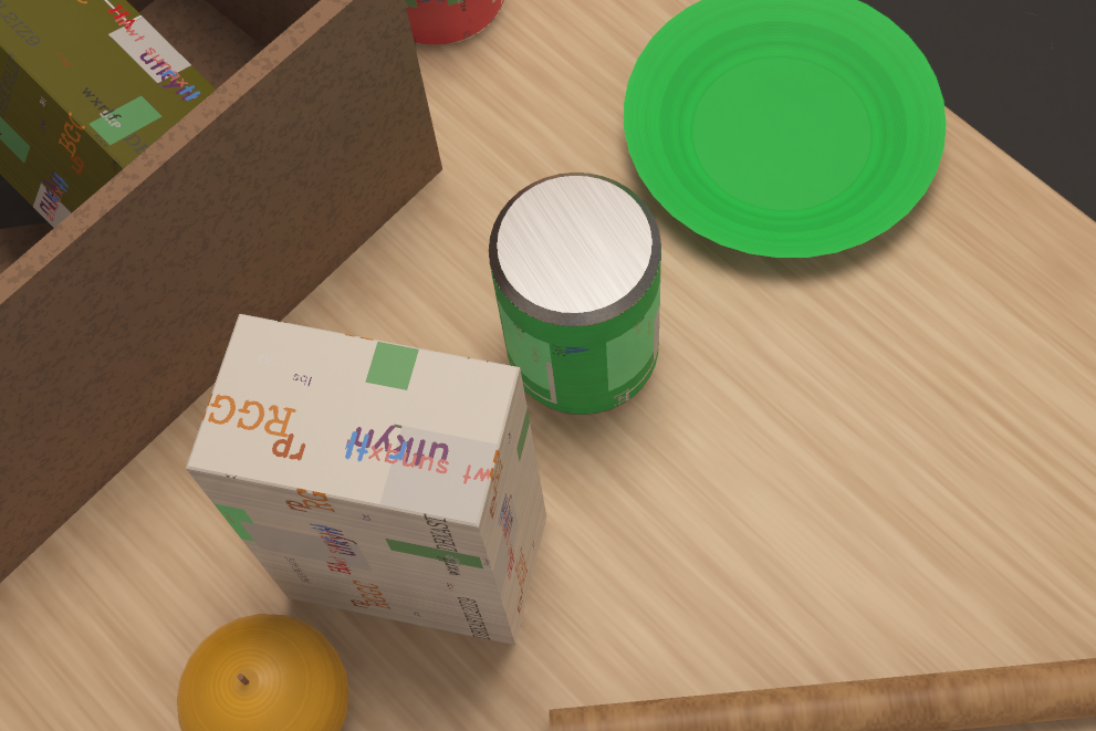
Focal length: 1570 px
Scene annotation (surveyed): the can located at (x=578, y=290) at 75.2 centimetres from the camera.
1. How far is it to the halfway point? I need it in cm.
It works out to 37.6 centimetres.
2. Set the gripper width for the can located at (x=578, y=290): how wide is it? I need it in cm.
8 centimetres wide.
